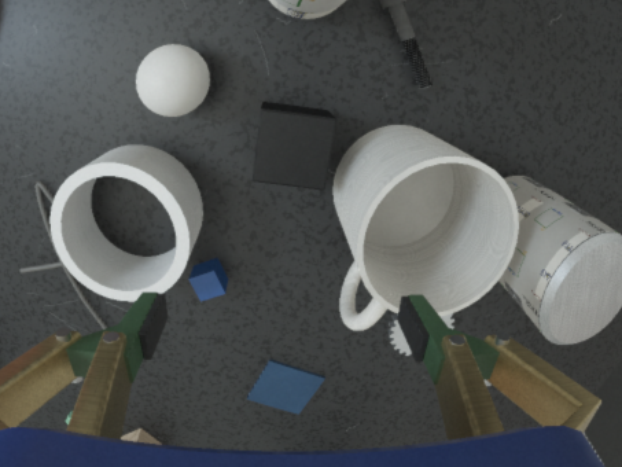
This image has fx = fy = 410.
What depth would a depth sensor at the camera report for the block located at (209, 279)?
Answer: 0.269 m.
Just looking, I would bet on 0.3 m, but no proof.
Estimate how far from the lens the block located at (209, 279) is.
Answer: 0.269 m.
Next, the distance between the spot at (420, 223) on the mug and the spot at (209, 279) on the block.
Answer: 0.152 m.
